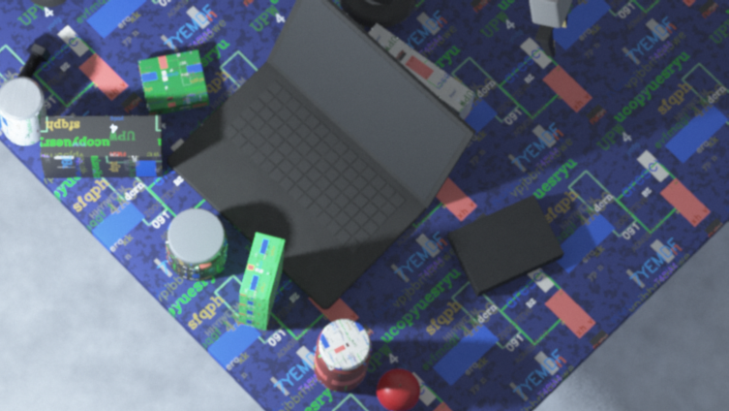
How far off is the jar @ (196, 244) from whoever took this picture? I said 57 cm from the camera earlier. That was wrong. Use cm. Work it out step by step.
Physical size ≈ 8.5 cm
Edge pixels: (166, 244), (226, 244)
Apparent size = 226 - 166 = 60 px
Focal length ≈ 2720 px
Depth = focal length * physical size / apparent size = 2720 * 8.5 / 60 = 385.3 cm
